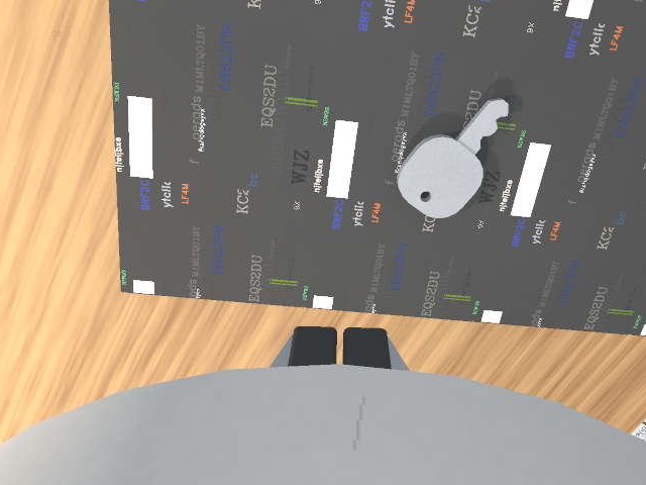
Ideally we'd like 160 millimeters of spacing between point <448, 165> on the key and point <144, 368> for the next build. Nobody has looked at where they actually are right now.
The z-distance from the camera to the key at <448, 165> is 187 millimeters.
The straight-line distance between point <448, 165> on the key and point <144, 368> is 156 millimeters.
